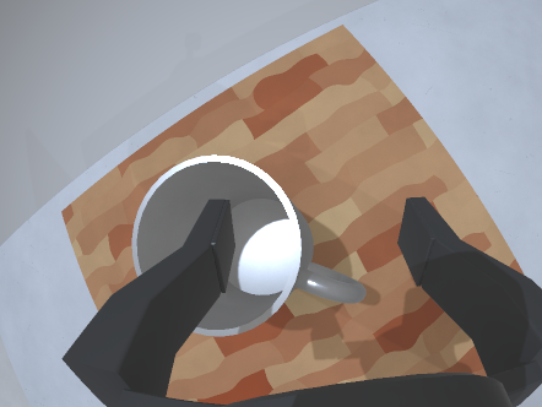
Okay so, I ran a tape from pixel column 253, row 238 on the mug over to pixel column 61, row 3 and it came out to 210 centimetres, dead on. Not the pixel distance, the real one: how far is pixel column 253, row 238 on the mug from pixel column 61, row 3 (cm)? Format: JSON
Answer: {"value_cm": 210}
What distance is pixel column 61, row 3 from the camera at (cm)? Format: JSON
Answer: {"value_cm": 134.8}
